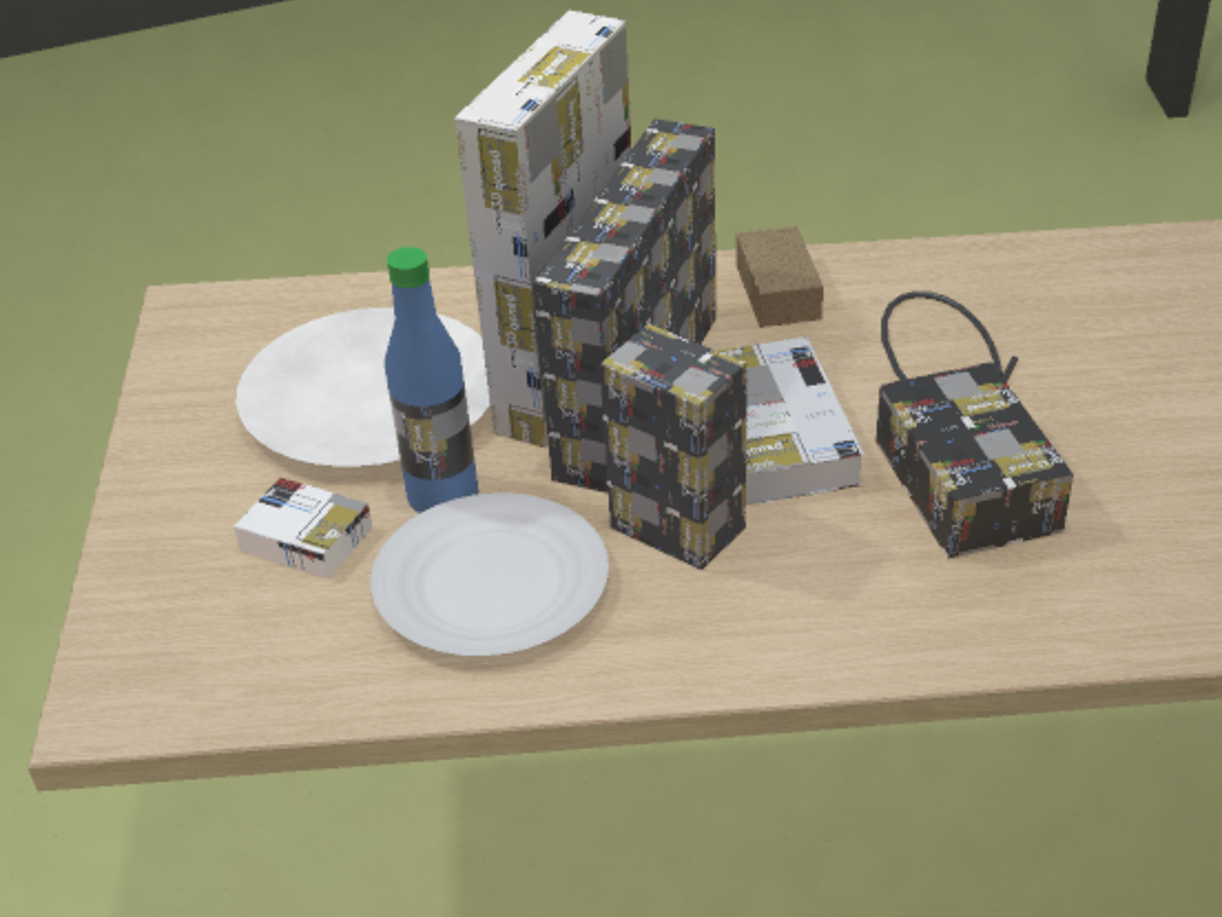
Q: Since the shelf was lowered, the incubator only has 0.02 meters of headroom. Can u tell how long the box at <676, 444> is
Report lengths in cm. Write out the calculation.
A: Depth: about 135.2 cm
Opposite edges: (672, 335), (672, 557)
Apparent size = 557 - 335 = 222 px
Focal length: about 1740 px
Real size = depth * apparent size / focal length = 135.2 * 222 / 1740 = 17.2 cm
